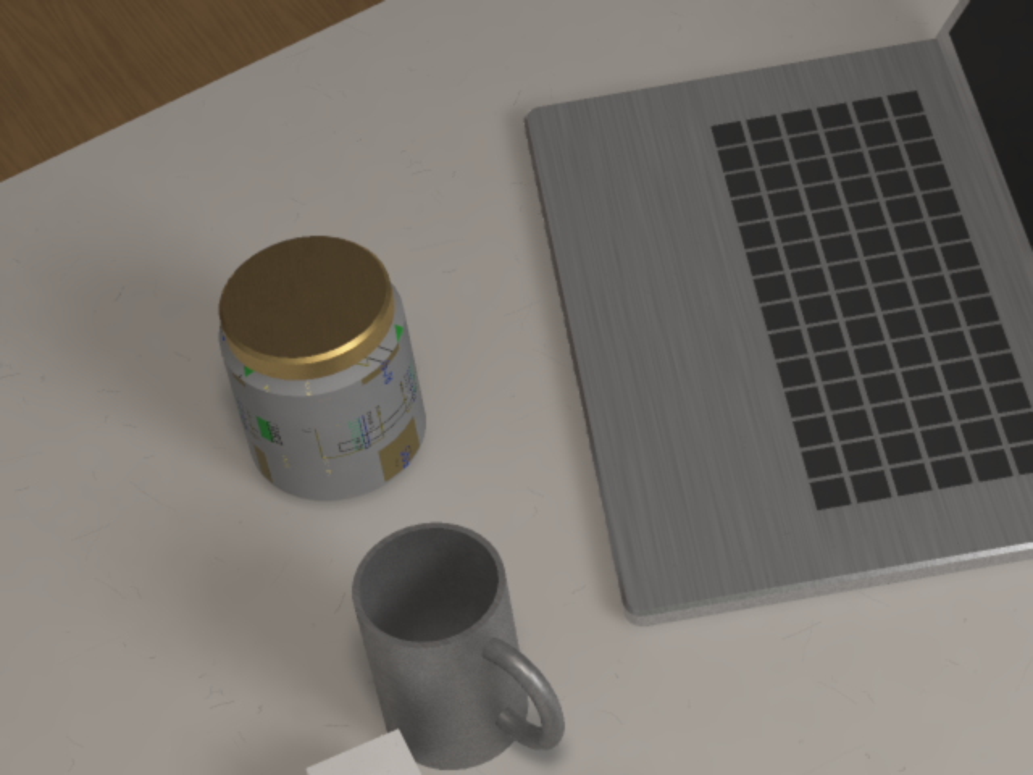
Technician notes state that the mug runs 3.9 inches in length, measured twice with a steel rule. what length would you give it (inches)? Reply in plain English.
It's 3.9 inches long.
